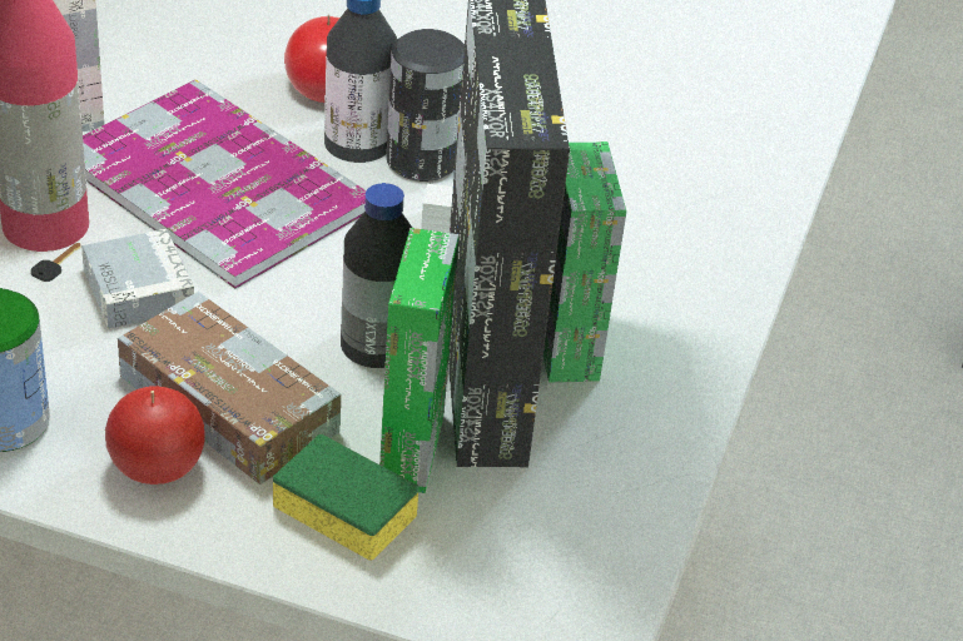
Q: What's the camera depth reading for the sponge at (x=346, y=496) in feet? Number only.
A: 4.9
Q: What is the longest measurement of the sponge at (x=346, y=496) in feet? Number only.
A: 0.3
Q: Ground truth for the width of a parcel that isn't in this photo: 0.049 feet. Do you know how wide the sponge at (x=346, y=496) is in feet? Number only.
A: 0.2
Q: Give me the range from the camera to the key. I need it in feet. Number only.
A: 5.6
